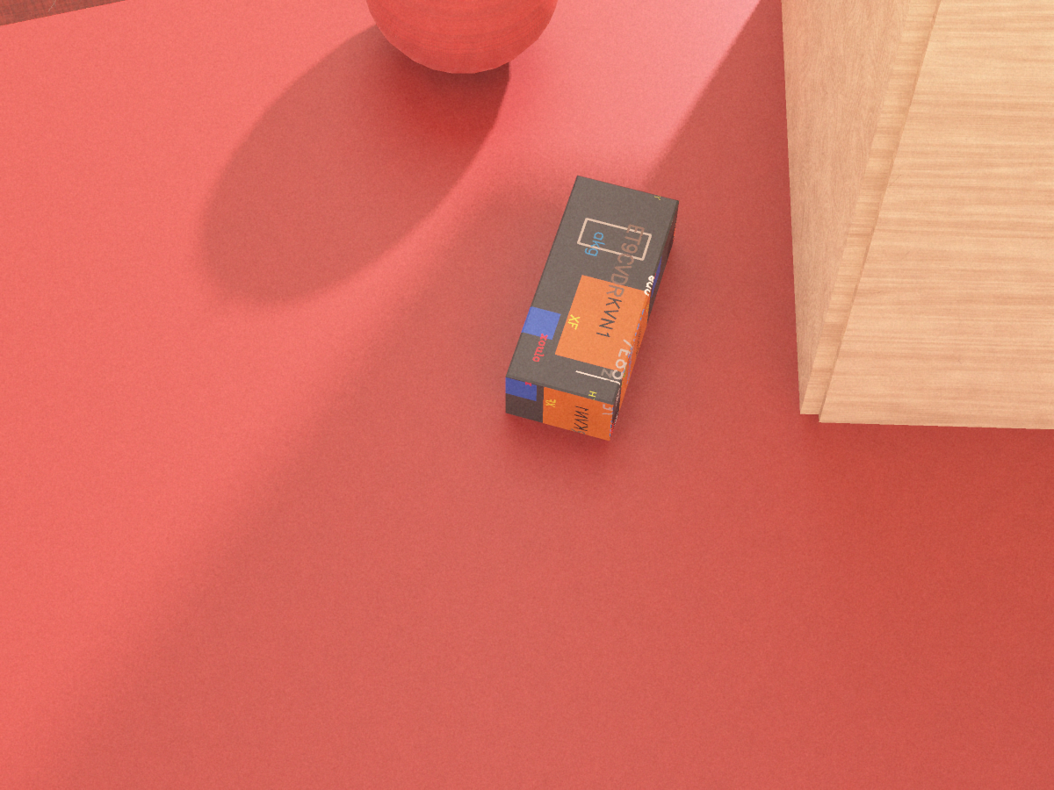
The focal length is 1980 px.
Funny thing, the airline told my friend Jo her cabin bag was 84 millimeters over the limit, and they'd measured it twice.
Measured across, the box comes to 44 millimeters.
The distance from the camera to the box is 755 millimeters.
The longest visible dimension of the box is 101 millimeters.
